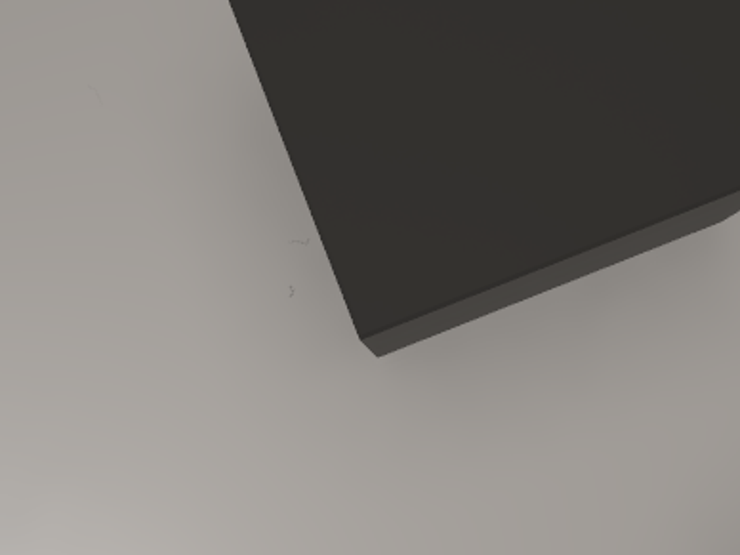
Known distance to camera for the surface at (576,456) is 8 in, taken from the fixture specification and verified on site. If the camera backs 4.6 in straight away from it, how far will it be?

12.6 in

